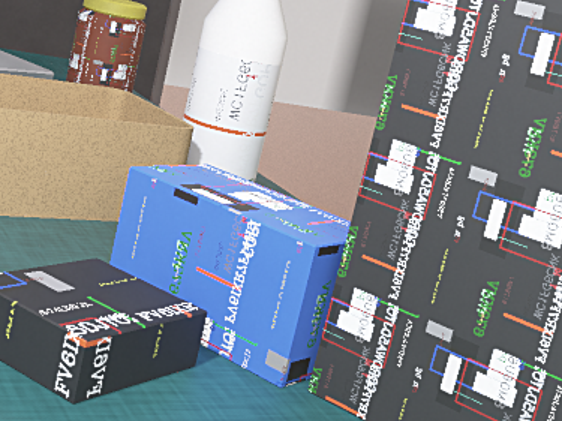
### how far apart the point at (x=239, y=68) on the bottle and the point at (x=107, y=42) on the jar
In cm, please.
37.8

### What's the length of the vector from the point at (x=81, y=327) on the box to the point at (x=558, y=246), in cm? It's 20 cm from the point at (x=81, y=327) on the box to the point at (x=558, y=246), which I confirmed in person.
20

